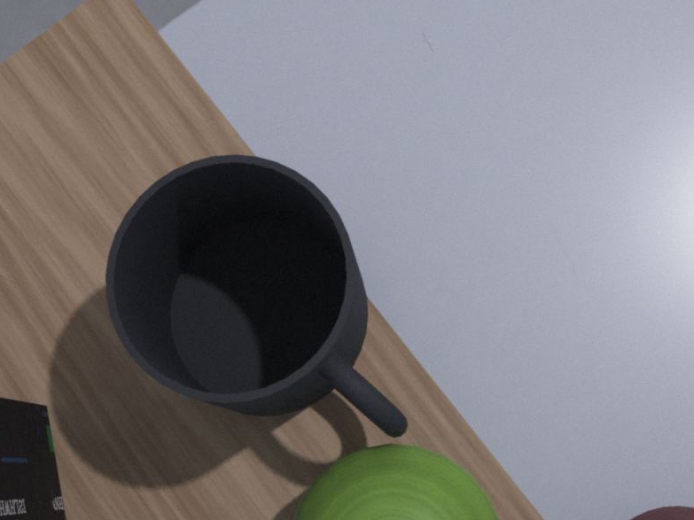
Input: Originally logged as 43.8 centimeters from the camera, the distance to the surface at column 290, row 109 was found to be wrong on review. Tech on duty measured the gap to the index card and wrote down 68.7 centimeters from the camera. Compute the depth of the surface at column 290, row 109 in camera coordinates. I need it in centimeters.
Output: 49.9 centimeters
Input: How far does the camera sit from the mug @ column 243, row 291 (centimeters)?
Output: 47.9 centimeters
